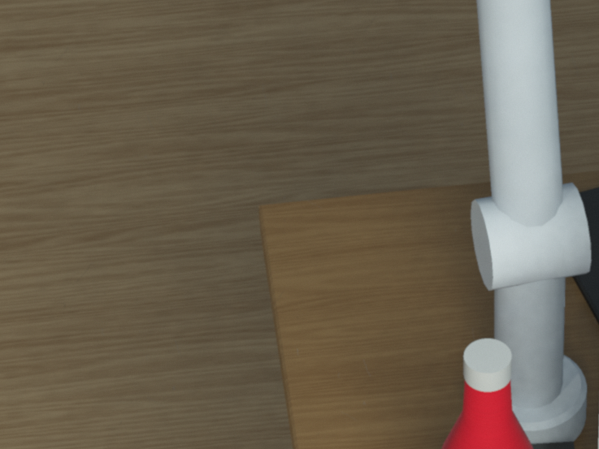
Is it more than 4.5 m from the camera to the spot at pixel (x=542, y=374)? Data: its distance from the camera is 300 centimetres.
No.
